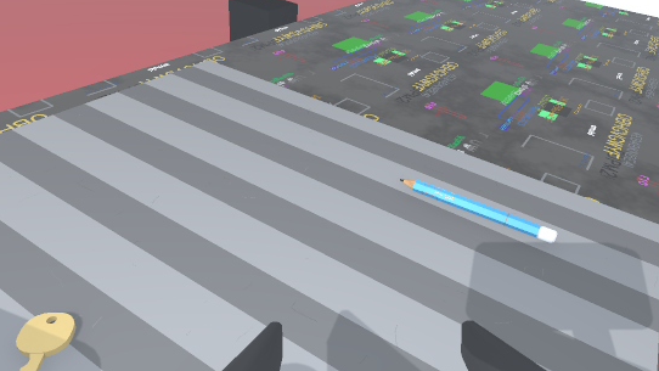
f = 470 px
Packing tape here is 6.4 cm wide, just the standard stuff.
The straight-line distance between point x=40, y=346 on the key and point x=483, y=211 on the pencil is 24 cm.
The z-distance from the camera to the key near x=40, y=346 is 19 cm.
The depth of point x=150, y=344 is 20 cm.
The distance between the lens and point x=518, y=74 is 51 cm.
